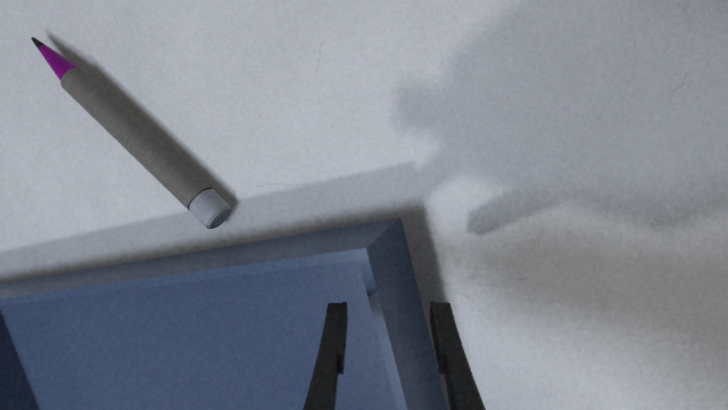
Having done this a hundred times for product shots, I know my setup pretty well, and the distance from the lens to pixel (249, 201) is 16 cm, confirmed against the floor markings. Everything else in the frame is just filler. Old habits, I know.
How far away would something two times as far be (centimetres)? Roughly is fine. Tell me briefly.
That comes to 32 cm.
